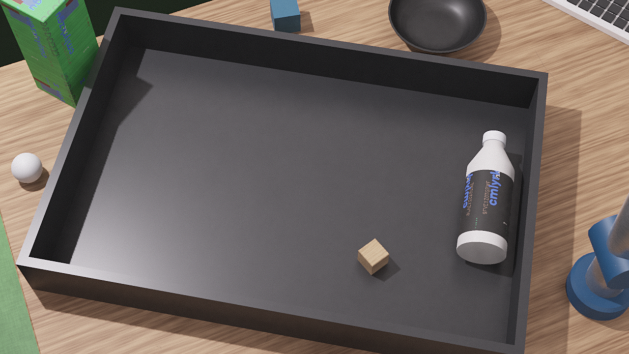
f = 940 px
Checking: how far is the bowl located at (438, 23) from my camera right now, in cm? about 138.3 cm
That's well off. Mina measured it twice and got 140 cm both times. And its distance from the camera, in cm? 140 cm
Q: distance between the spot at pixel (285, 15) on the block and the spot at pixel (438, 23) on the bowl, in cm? about 22.9 cm
